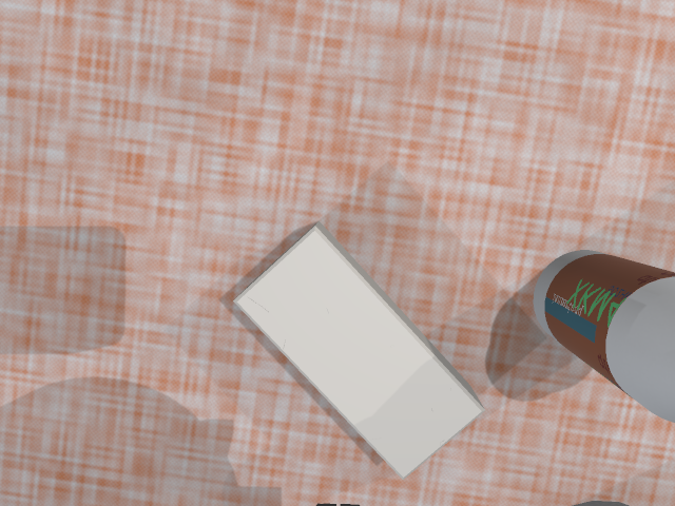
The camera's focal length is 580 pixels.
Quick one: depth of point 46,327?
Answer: It's about 26.1 centimeters away.
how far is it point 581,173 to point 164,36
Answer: Around 18.8 centimeters, point to point.
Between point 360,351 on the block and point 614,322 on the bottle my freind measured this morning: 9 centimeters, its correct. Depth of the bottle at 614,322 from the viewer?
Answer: The depth is 17.6 centimeters.
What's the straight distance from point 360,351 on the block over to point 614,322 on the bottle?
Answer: No need to estimate: it's 9 centimeters.
